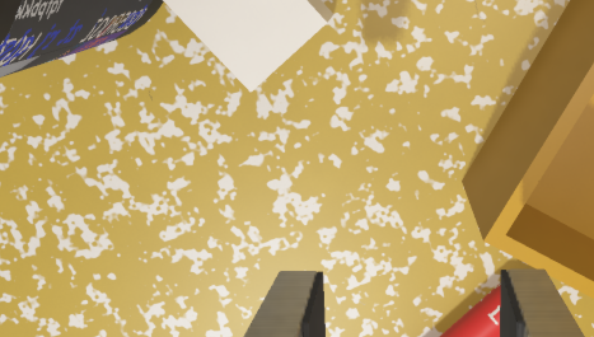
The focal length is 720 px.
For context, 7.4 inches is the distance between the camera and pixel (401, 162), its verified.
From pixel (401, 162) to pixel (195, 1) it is 2.6 inches.
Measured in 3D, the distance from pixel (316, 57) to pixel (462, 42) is 1.5 inches.
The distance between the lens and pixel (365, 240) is 7.7 inches.
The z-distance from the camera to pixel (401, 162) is 7.4 inches.
